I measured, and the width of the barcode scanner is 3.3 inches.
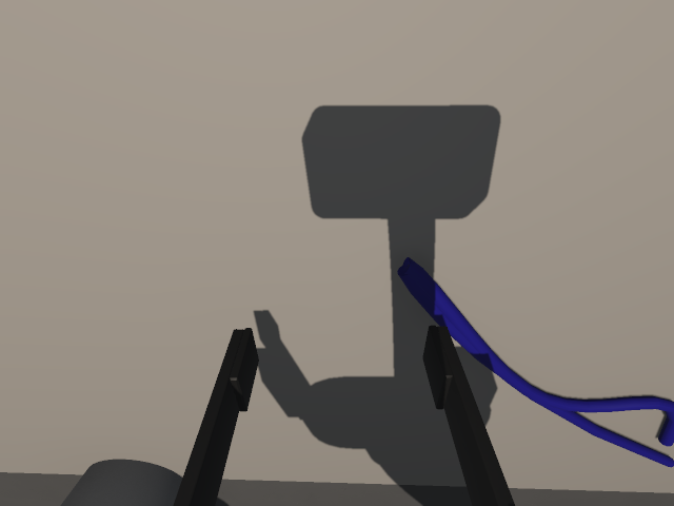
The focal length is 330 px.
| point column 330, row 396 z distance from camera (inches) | 6.5 |
